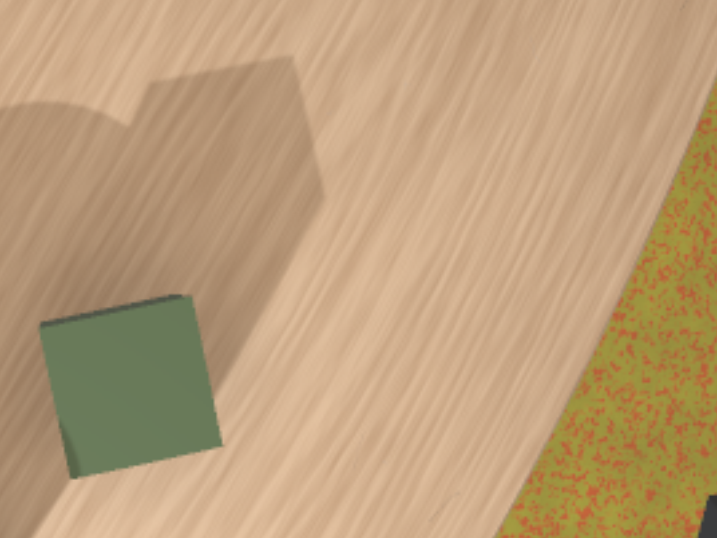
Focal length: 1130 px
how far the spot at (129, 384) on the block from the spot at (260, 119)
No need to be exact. 11 cm
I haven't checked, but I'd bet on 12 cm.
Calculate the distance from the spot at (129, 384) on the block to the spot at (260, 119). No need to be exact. 11 cm
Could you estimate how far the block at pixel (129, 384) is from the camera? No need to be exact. 30 cm
